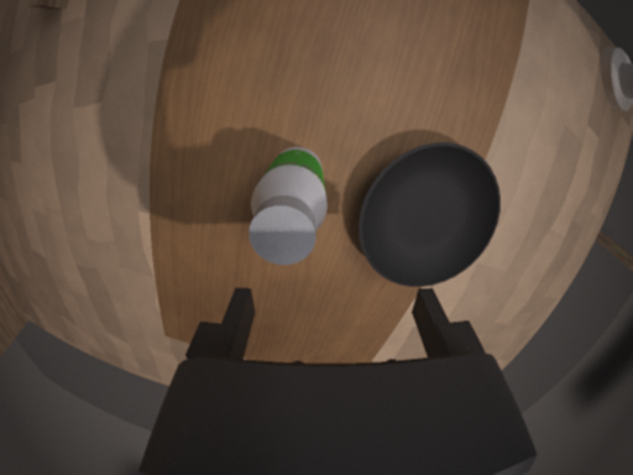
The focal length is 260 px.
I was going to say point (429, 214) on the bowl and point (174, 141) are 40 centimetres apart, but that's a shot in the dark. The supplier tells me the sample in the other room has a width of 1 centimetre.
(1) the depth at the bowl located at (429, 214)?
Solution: 23 centimetres
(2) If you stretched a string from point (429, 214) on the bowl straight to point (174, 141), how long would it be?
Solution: 24.4 centimetres
